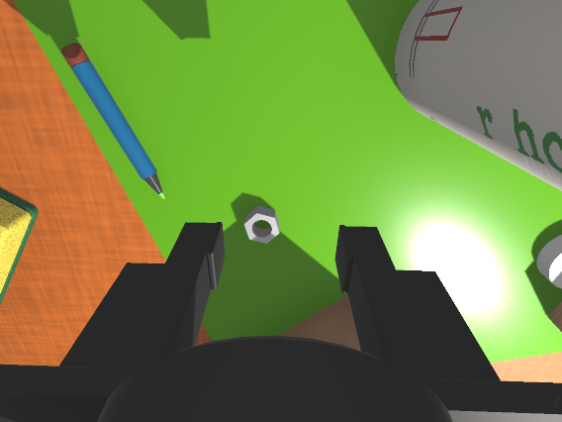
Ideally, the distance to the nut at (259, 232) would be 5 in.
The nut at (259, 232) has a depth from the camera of 8 in.
